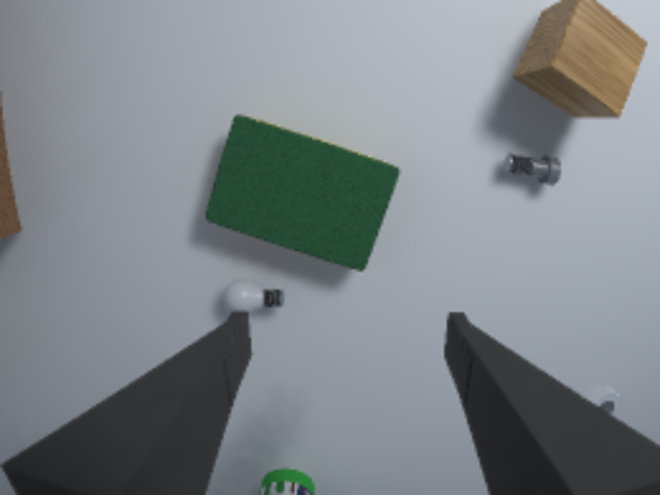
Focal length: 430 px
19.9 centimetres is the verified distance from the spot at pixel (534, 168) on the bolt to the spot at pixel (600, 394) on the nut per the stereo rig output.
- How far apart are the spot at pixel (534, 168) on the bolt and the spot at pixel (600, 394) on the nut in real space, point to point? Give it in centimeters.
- 19.9 centimetres
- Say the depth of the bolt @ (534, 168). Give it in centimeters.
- Approx. 23.9 centimetres
